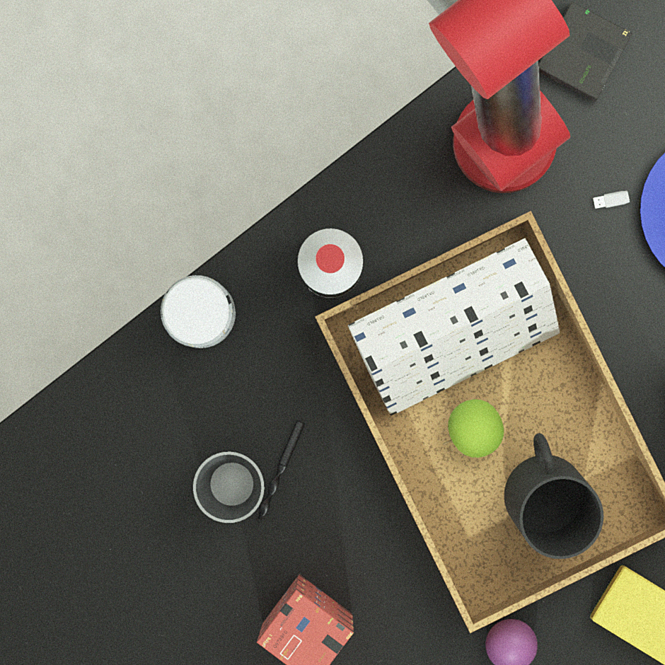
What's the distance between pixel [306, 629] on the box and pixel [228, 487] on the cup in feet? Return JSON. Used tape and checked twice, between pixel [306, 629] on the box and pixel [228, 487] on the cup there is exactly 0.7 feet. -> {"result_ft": 0.7}
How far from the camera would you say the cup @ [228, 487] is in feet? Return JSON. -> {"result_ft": 7.5}
